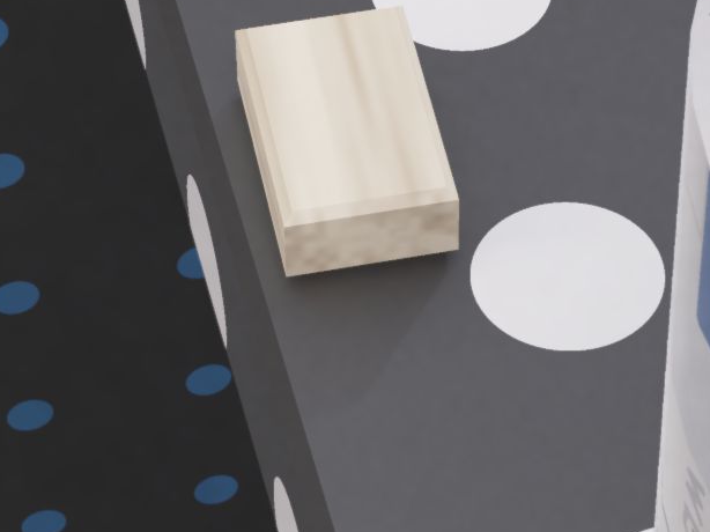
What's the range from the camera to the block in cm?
Roughly 44.4cm from the viewpoint.
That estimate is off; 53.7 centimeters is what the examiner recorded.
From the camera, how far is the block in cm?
According to the information above, 53.7cm.
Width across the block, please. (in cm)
2.5cm wide.
